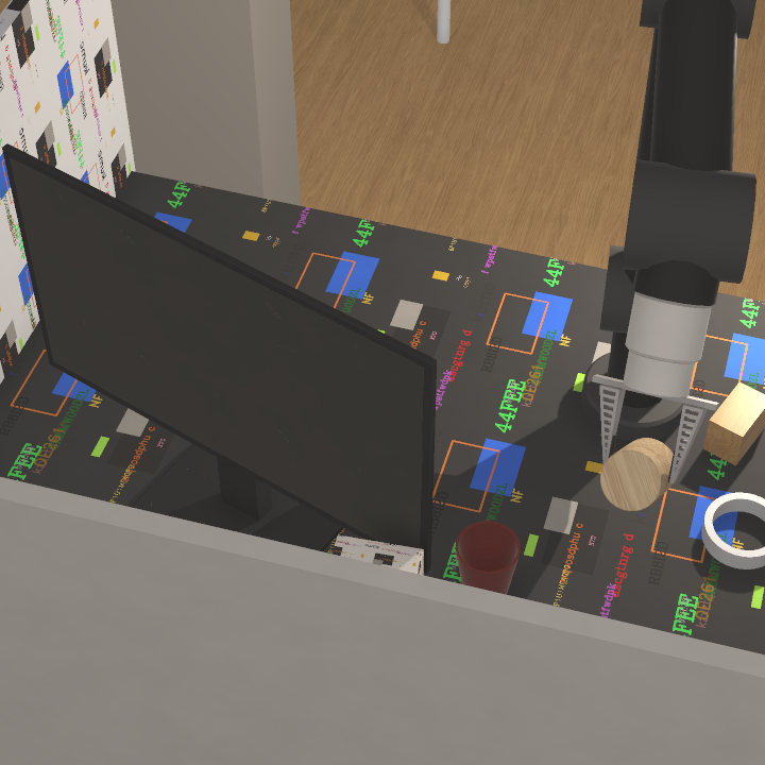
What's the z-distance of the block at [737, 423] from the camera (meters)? 2.05 m.
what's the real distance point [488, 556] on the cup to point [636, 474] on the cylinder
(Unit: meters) 0.41 m.
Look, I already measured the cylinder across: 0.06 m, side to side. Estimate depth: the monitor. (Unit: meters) 1.92 m.
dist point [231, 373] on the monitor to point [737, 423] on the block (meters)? 0.68 m.
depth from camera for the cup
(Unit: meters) 2.08 m.
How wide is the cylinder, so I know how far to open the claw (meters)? 0.06 m.
